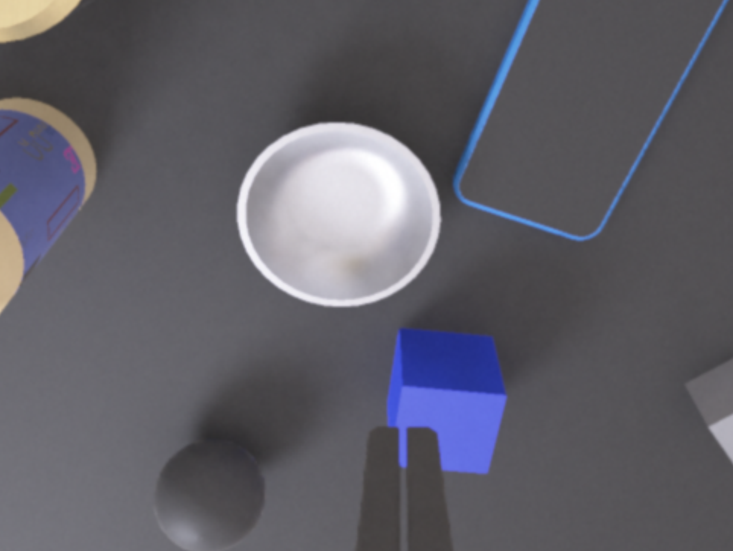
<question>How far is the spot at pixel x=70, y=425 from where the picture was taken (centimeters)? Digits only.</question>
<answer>41.9</answer>
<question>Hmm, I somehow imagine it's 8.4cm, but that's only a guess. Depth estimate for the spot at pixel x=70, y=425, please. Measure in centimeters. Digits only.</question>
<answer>41.9</answer>
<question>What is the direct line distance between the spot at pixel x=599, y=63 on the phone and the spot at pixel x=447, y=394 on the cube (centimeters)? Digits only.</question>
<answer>15.4</answer>
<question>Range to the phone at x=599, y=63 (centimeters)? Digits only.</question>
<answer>31.3</answer>
